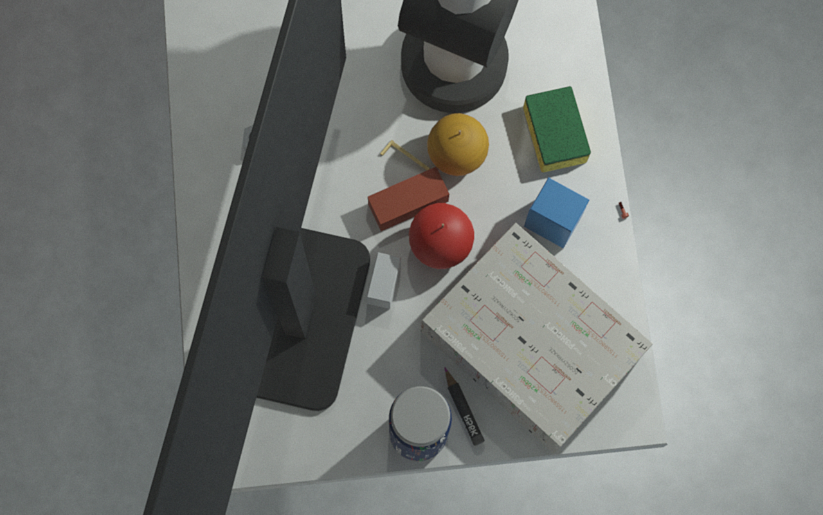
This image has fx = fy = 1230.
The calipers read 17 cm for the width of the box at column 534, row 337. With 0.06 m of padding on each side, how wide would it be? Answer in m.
0.29 m
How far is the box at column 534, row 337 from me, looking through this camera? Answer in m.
1.14 m
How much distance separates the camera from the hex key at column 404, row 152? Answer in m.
1.24 m
